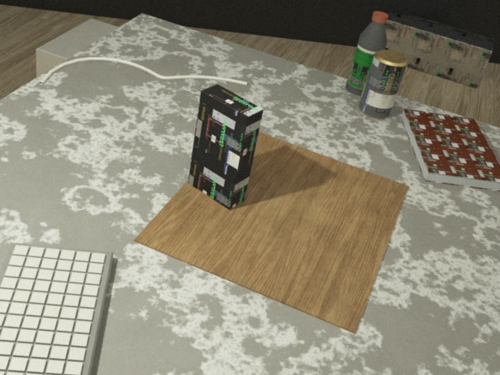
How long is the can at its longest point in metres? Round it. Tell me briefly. Roughly 0.13 m at its longest.
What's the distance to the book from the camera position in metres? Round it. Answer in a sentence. I'd estimate 1.21 m.
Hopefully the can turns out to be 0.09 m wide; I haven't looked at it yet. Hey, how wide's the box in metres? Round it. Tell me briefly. Maybe 0.09 m.
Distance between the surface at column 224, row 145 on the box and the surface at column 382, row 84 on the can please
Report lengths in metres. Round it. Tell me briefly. Somewhere around 0.45 m.
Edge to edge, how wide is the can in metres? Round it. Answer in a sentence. I'd say 0.06 m.
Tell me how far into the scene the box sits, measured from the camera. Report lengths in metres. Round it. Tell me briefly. About 0.93 m.
